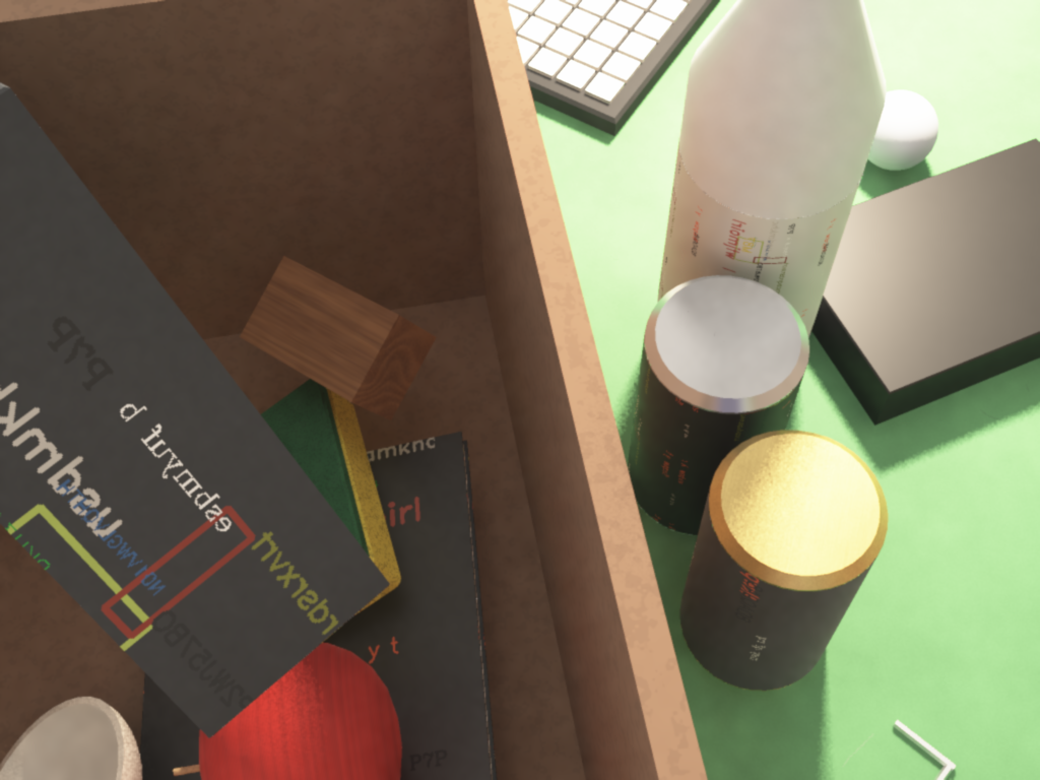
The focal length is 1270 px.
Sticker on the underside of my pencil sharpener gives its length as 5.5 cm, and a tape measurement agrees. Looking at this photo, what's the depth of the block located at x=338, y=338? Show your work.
Real span ≈ 7.8 cm
Endpoints: (262, 297), (413, 379)
Span in pixels = √((413 − 262)² + (379 − 297)²) = 172 px
Distance = focal length × real span ÷ span in pixels = 1270 × 7.8 ÷ 172 = 57.6 cm
